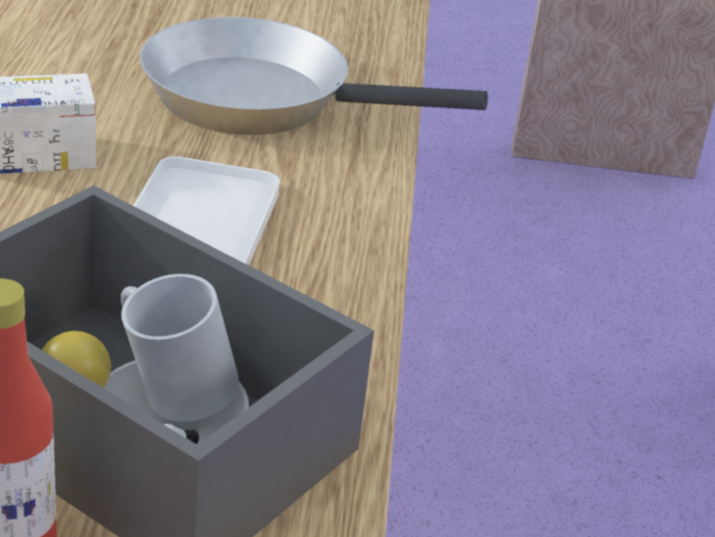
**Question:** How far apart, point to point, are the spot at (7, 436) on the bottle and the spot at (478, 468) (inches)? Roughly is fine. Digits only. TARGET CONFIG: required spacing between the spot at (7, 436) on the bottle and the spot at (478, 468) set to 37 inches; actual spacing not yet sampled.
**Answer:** 54

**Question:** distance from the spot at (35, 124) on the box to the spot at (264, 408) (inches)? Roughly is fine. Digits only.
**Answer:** 22

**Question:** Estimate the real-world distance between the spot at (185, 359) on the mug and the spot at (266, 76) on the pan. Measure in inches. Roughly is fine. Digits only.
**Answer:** 27

